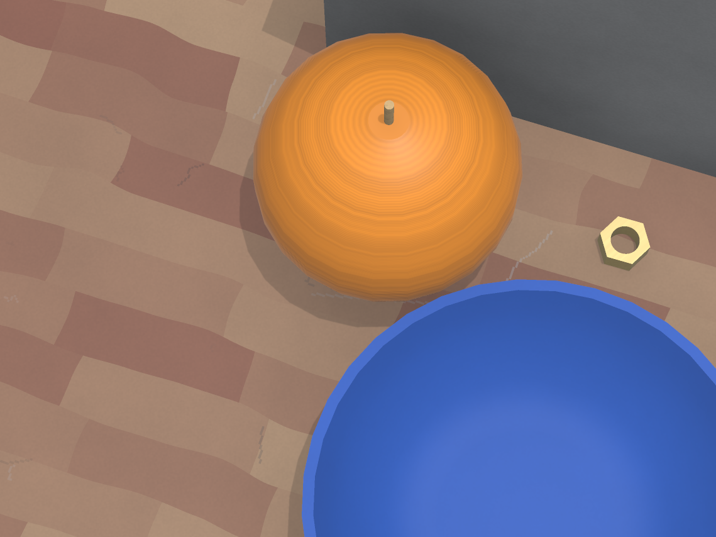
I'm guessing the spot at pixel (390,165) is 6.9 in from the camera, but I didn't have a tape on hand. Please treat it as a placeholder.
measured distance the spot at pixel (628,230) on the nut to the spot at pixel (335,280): 3.7 in
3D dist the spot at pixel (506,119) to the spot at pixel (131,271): 4.7 in
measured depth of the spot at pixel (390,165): 17.6 in
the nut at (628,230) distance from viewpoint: 19.9 in
